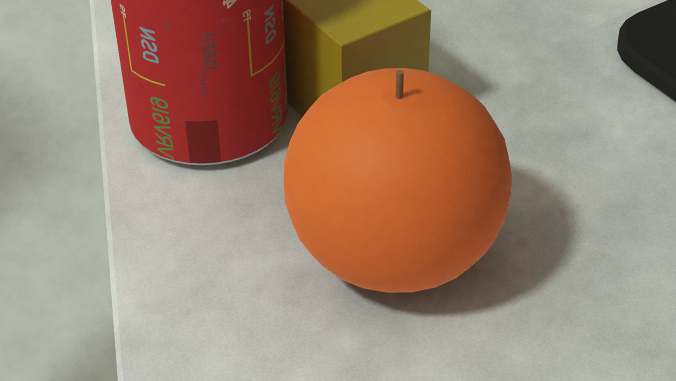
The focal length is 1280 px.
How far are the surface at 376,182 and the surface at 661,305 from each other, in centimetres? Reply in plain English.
The distance from the surface at 376,182 to the surface at 661,305 is 12 centimeters.
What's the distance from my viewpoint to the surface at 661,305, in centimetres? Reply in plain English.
The camera sees the surface at 661,305 at a depth of 45.5 centimeters.
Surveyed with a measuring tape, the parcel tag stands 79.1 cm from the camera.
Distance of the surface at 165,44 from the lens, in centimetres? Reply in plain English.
The z-distance from the camera to the surface at 165,44 is 47.2 centimeters.
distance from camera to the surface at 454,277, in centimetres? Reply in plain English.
The surface at 454,277 sits 44.5 centimeters from the camera.
